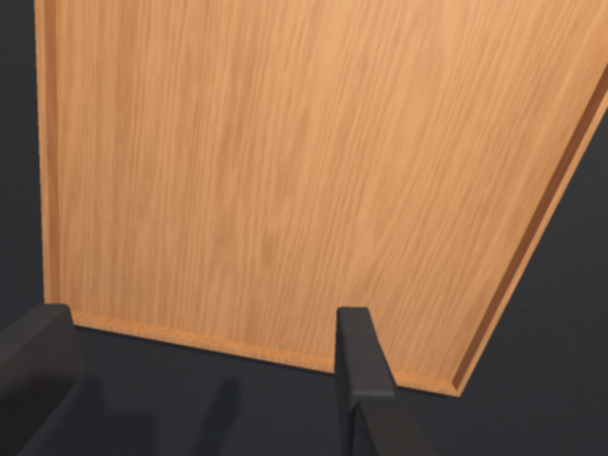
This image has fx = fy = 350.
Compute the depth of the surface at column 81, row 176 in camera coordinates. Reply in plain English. The surface at column 81, row 176 sits 0.184 m from the camera.
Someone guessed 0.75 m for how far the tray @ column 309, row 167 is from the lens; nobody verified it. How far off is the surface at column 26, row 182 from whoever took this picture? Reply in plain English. The camera sees the surface at column 26, row 182 at a depth of 0.188 m.
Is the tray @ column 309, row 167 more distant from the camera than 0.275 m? No.
